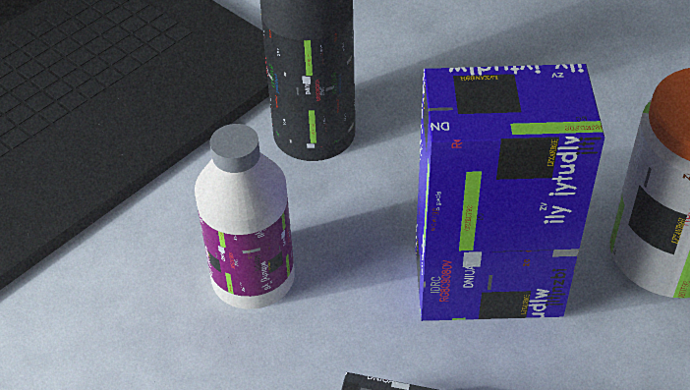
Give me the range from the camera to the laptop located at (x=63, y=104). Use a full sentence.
The camera sees the laptop located at (x=63, y=104) at a depth of 34 inches.

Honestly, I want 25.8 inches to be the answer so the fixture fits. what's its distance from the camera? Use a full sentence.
The laptop located at (x=63, y=104) has a depth from the camera of 34 inches.

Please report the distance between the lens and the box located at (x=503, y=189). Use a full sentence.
The depth of the box located at (x=503, y=189) is 24.8 inches.

